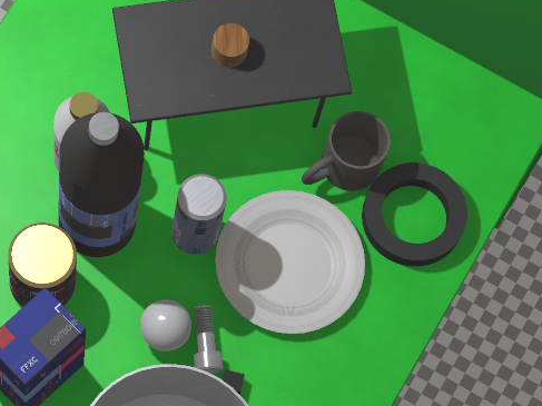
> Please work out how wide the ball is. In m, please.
Around 0.05 meters.
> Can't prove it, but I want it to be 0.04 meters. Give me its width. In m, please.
Around 0.05 meters.
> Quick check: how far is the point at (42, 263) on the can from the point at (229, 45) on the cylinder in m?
Around 0.31 meters.
